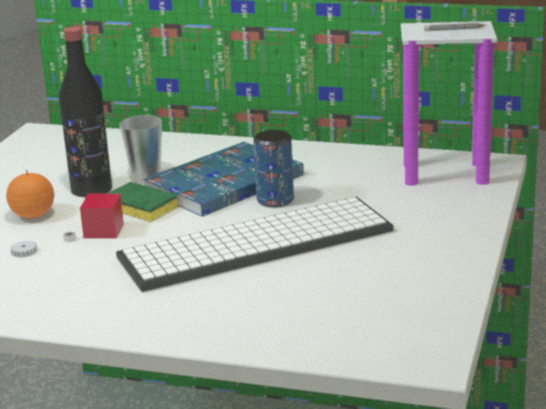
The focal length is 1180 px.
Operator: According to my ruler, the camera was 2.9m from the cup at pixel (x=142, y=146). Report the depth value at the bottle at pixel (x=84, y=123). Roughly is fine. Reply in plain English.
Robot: 2.8m.
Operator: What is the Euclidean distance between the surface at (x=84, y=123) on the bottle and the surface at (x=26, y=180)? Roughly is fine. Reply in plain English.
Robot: 0.2m
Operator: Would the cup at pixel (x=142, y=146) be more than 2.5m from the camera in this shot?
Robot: Yes
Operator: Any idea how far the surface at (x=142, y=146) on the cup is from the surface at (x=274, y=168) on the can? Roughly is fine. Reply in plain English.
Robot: I get 0.4m.
